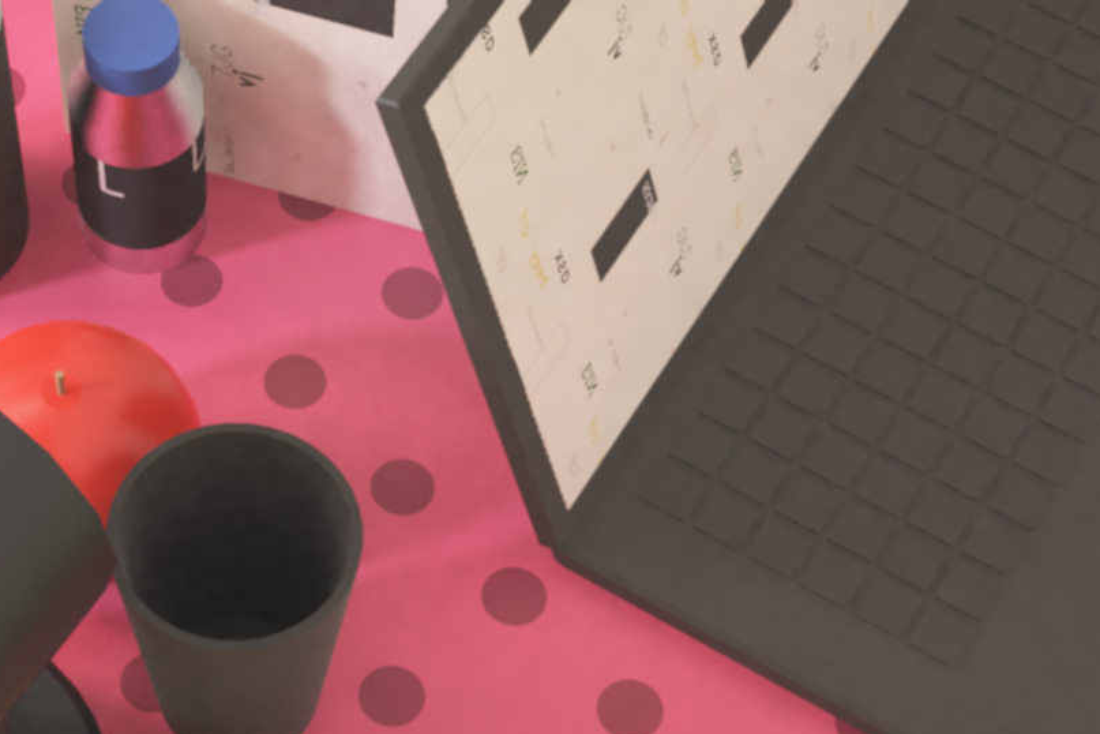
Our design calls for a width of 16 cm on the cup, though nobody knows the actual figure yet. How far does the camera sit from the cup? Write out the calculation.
Actual span ≈ 6.8 cm
Edges: (132, 627), (361, 546)
Span in the image = √((361 − 132)² + (627 − 546)²) = 243 px
Focal length ≈ 2900 px
Depth = focal length × actual span / span in the image = 2900 × 6.8 / 243 = 81.2 cm
